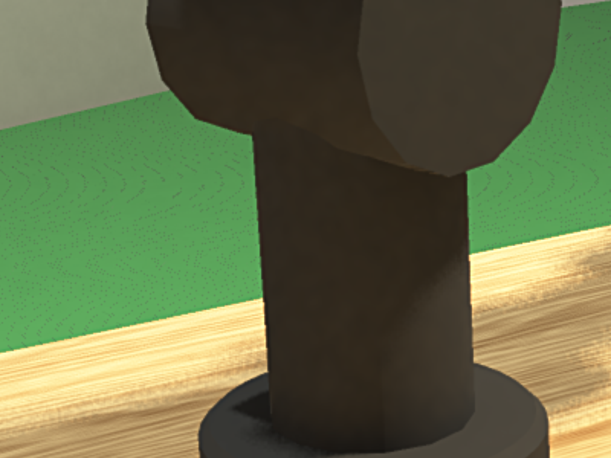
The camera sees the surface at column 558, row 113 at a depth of 452.2 centimeters.
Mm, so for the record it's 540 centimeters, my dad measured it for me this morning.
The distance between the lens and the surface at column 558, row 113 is 540 centimeters.
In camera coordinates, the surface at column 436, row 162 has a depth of 62.5 centimeters.
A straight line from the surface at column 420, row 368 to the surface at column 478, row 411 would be 5 centimeters long.
